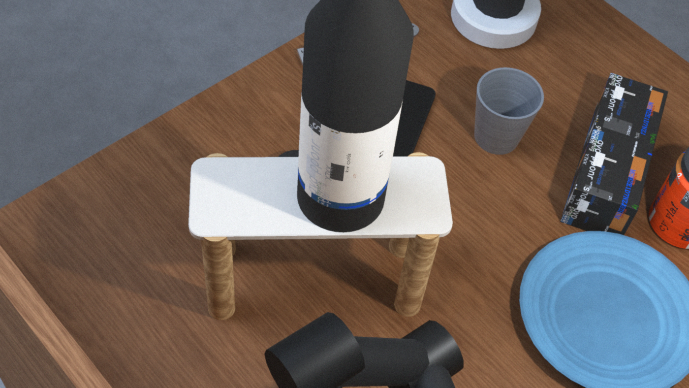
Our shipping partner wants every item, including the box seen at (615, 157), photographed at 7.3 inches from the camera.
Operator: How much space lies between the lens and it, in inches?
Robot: 44.9
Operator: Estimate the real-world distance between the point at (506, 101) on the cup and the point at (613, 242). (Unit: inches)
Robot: 8.8
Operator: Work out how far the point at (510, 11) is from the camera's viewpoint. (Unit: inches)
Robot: 51.2
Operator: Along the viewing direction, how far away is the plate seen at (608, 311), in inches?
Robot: 43.2
